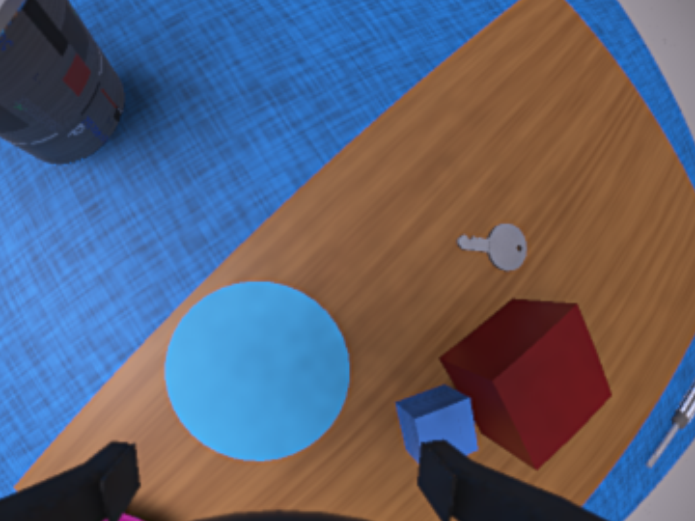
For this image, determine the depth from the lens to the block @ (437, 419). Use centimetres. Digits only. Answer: 19.6
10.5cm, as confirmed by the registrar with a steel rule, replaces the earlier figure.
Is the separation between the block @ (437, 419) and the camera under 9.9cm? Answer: nope
